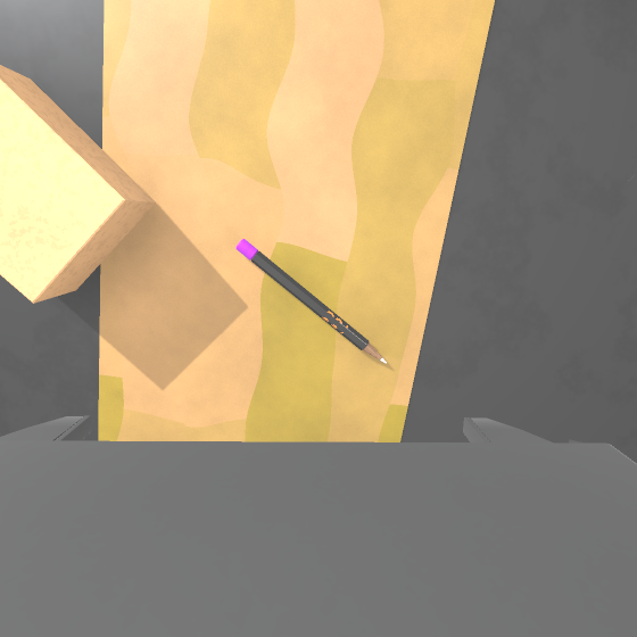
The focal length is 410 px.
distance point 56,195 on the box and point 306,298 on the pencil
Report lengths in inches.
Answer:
6.4 in.
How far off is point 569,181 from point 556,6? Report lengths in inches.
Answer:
4.2 in.
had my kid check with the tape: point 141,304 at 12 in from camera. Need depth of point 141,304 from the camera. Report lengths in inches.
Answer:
12 in.
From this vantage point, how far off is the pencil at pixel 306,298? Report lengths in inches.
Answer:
11.6 in.
